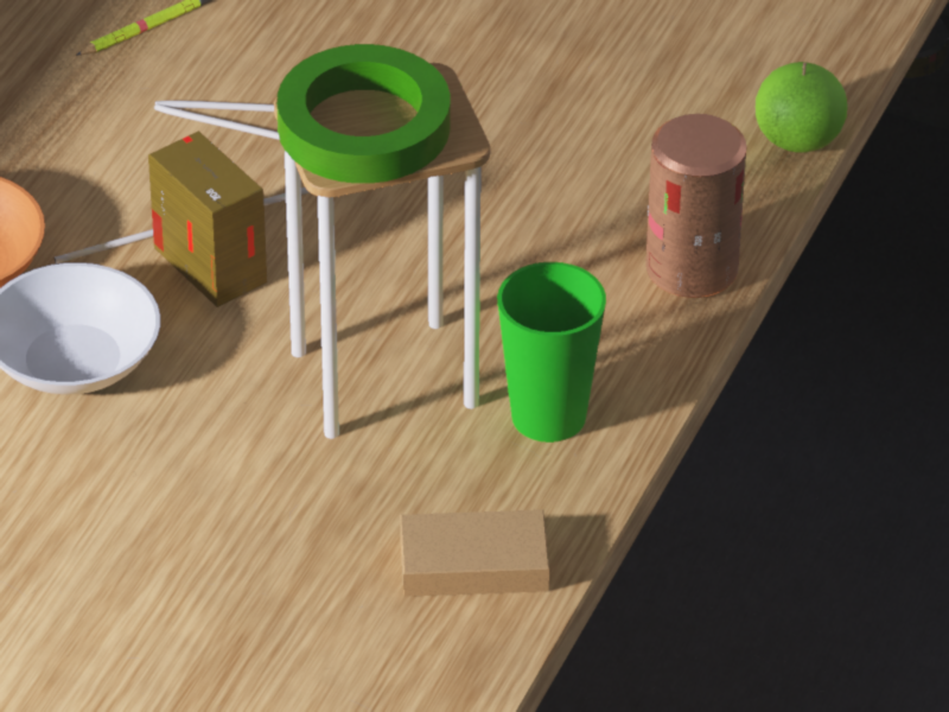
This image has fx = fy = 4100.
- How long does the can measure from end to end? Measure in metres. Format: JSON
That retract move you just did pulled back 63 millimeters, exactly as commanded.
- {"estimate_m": 0.13}
